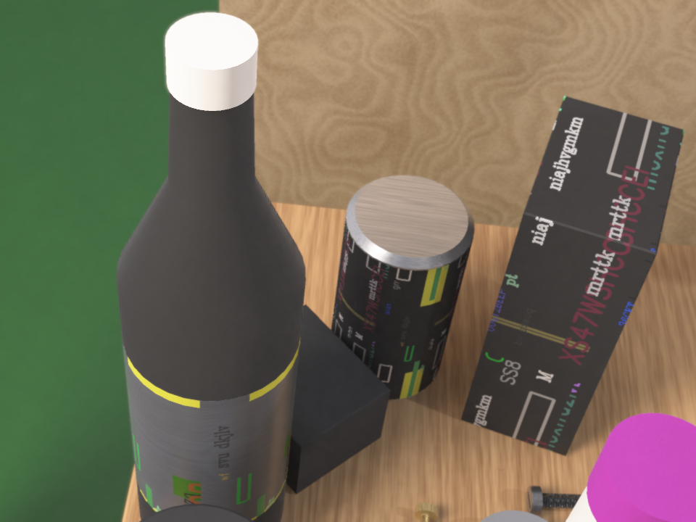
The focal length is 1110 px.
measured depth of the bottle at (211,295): 0.41 m
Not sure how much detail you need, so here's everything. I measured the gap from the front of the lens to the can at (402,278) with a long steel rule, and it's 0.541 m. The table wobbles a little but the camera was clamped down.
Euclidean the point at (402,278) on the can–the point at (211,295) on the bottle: 0.158 m
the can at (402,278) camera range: 0.541 m
